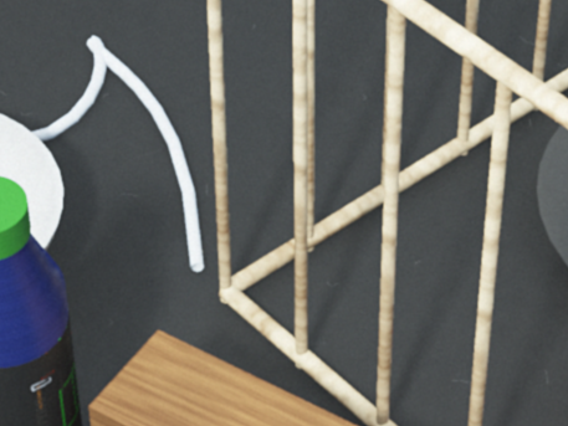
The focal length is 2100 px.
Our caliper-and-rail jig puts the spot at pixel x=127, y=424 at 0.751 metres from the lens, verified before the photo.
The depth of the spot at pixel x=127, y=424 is 0.751 metres.
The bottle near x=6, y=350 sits 0.737 metres from the camera.
